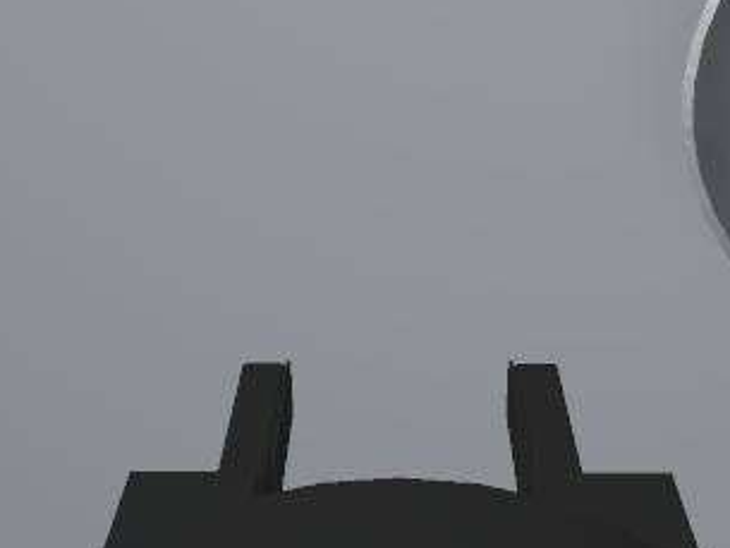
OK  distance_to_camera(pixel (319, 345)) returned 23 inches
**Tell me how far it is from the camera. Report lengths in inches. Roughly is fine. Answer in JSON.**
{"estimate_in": 23}

